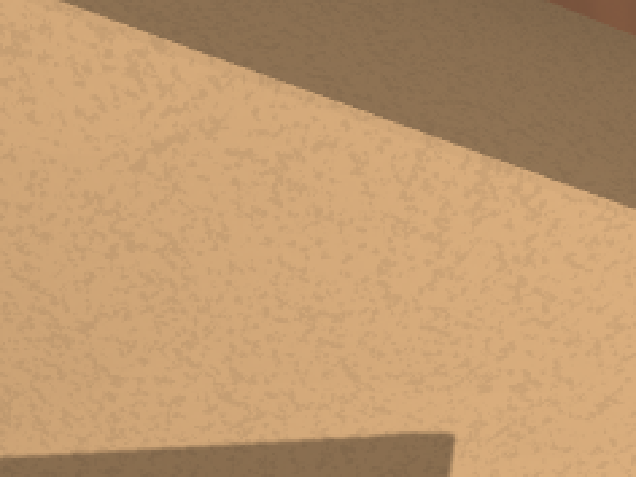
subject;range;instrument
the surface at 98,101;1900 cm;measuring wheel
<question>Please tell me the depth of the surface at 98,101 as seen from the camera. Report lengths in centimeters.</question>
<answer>I think there's been a mix-up: it looks like 9.7 cm, not 1900 cm.</answer>
